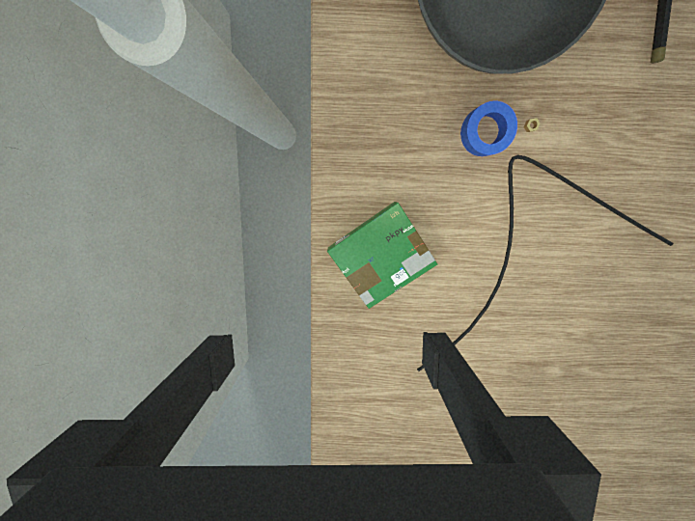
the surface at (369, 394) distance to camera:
41.8 centimetres
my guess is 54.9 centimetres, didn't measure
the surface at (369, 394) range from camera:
41.8 centimetres
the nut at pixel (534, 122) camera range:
33.3 centimetres
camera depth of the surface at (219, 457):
125.2 centimetres
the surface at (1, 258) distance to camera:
30.8 centimetres
